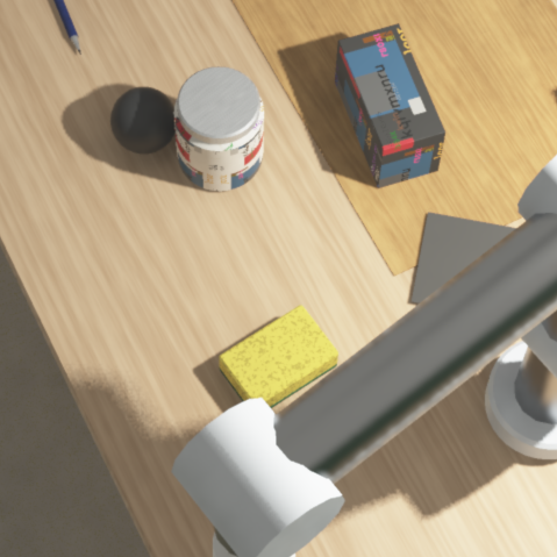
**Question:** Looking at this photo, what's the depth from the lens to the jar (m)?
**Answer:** 1.71 m from the camera.

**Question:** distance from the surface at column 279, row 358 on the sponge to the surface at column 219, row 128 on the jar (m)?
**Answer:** Approximately 0.22 m.

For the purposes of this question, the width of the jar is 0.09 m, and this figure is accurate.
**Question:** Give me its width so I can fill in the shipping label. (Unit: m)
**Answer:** 0.09 m

